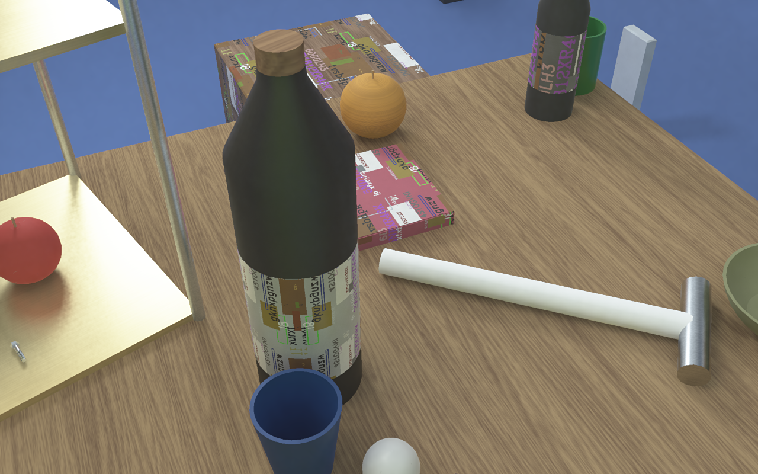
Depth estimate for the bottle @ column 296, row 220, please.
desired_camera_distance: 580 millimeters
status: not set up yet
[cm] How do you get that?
True span ≈ 8.4 cm
Edge pixels: (233, 219), (356, 215)
Span in the image = √((356 − 233)² + (219 − 215)²) = 123 px
Focal length ≈ 780 px
Distance from the camera = focal length × true span ÷ span in the image = 780 × 8.4 ÷ 123 = 53.3 cm
